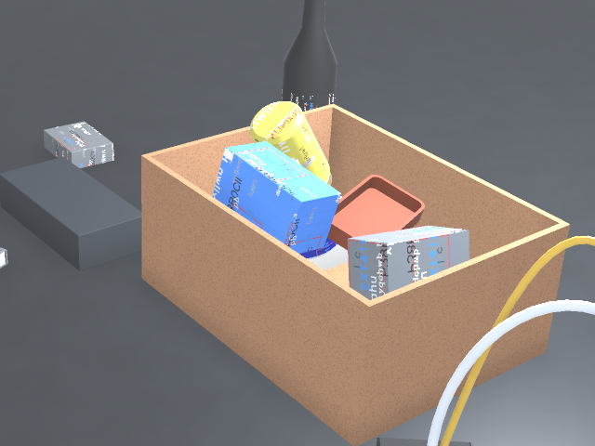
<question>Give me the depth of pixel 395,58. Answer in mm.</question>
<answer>2217 mm.</answer>
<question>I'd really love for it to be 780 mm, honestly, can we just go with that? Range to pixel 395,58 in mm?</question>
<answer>2217 mm.</answer>
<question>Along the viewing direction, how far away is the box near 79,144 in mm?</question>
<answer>1730 mm.</answer>
